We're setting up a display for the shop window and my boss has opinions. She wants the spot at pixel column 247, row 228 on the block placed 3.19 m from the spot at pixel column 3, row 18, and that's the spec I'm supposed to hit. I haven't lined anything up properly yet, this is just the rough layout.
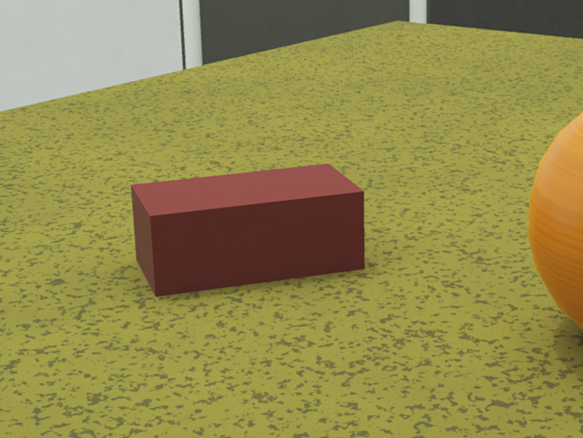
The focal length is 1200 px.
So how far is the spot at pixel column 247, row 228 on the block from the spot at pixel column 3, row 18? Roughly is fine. about 3.32 m
